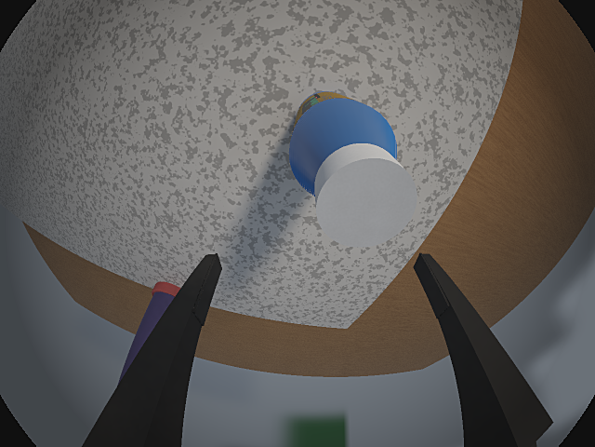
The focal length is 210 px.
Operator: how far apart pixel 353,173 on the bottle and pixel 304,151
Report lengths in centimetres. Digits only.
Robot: 3.2
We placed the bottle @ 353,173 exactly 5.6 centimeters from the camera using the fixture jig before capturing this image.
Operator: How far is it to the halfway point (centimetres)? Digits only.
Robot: 2.8
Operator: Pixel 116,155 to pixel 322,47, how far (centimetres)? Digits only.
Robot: 27.6
